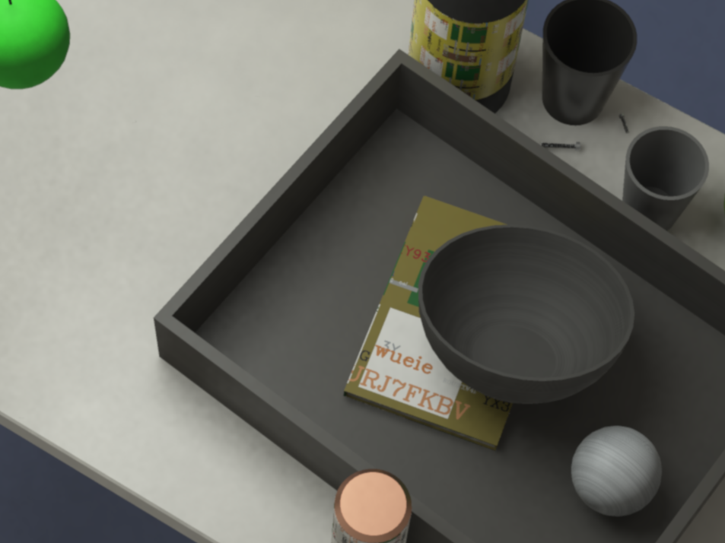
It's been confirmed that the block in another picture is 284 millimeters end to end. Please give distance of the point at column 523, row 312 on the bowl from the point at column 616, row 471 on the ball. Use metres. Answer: 0.16 metres
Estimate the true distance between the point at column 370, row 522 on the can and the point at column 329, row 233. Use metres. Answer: 0.31 metres
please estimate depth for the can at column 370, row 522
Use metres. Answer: 1.32 metres
